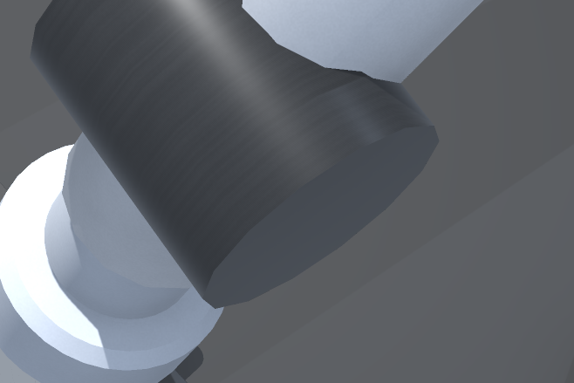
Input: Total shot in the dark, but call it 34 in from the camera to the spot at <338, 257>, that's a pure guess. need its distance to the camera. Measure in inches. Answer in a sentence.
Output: The distance from the camera to the spot at <338, 257> is 33.3 in.
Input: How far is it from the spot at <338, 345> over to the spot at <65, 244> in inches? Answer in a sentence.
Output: A straight line from the spot at <338, 345> to the spot at <65, 244> would be 9.5 in long.
